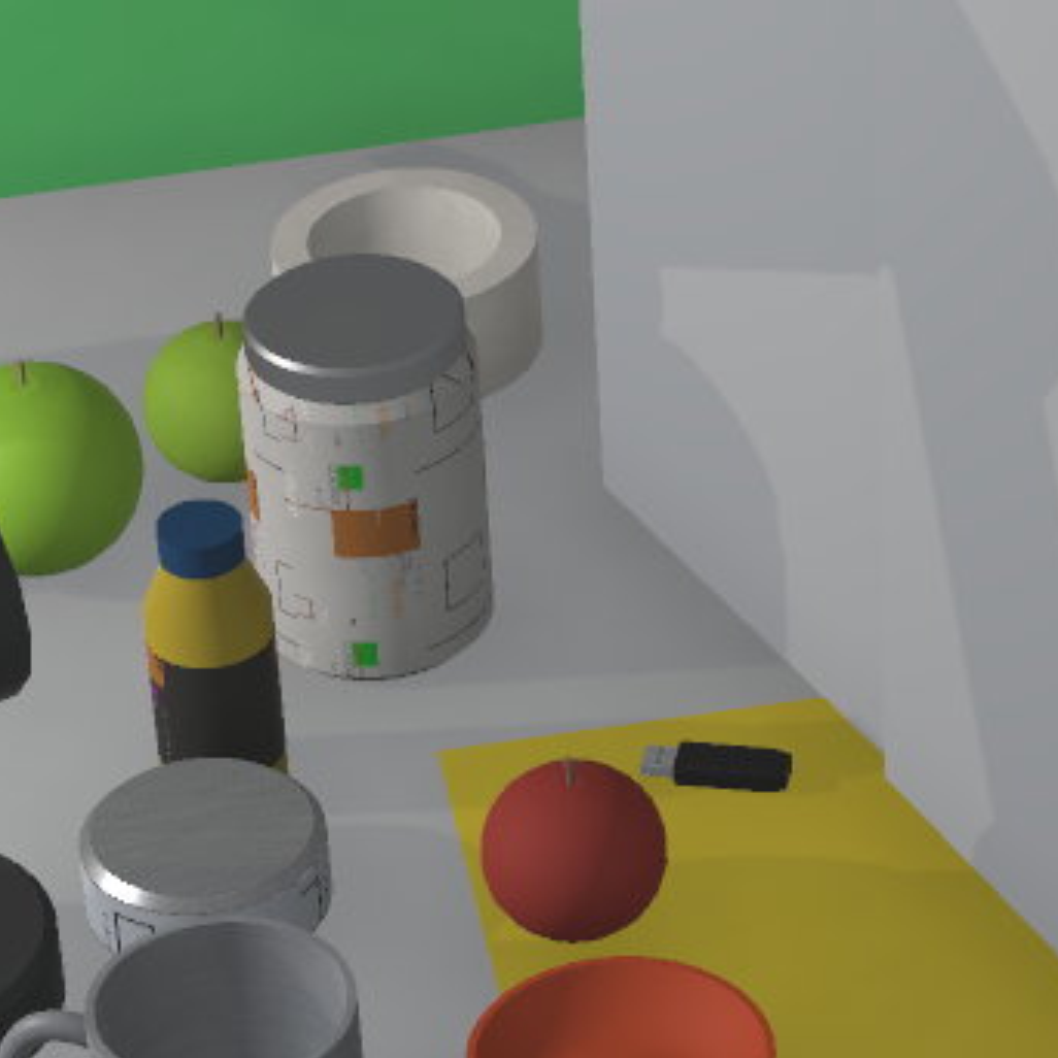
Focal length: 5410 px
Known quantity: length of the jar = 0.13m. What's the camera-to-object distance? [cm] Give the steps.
Actual size ≈ 13.0 cm (your figure)
Edge pixels: (347, 254), (386, 679)
Apparent size = √((386 - 347)² + (679 - 254)²) = 427 px
Depth = focal length × actual size / apparent size = 5410 × 13.0 / 427 = 164.7 cm
